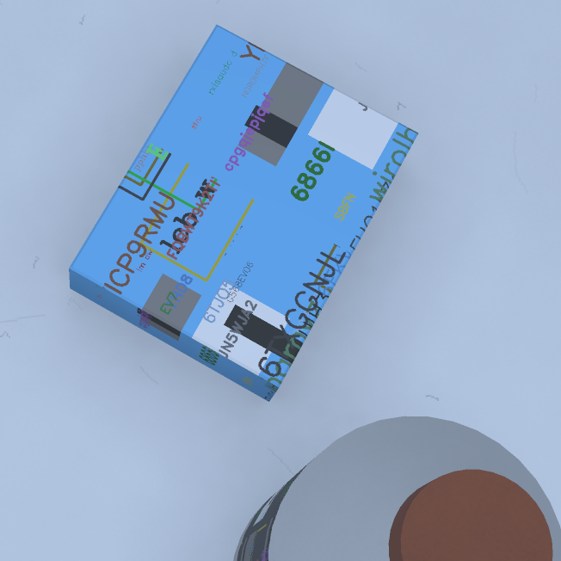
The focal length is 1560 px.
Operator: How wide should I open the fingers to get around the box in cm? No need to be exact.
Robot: 7
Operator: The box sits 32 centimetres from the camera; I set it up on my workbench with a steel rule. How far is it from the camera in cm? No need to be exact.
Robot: 32
